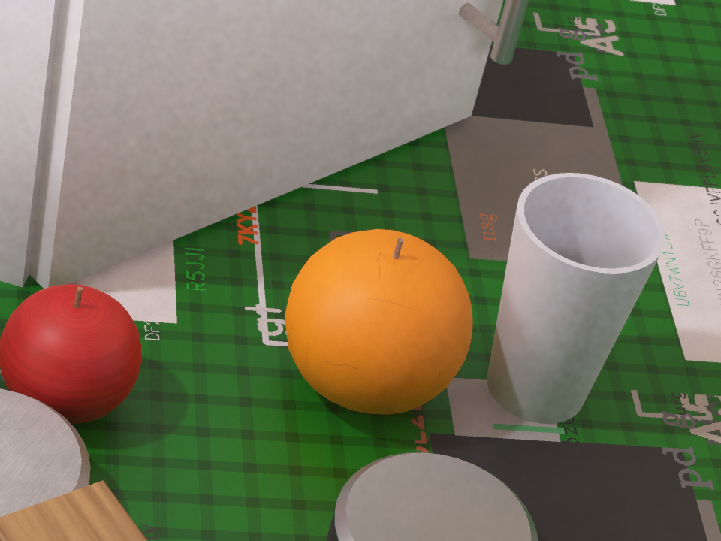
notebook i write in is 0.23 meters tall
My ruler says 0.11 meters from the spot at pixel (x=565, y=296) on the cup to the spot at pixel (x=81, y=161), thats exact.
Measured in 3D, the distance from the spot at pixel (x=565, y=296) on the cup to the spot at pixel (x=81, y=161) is 0.11 meters.
